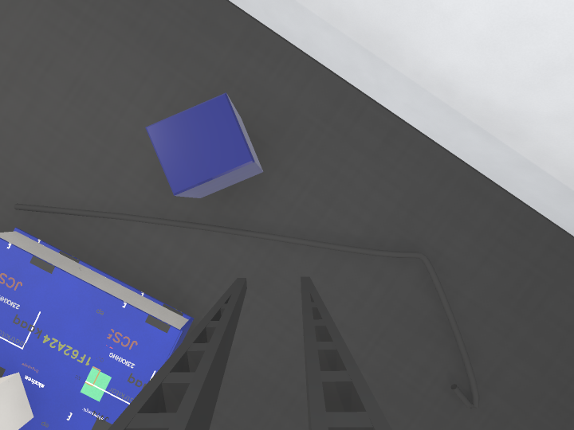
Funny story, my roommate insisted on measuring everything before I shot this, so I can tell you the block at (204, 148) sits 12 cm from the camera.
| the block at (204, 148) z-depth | 12 cm |
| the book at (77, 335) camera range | 14.3 cm |
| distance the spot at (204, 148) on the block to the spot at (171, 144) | 1.4 cm |
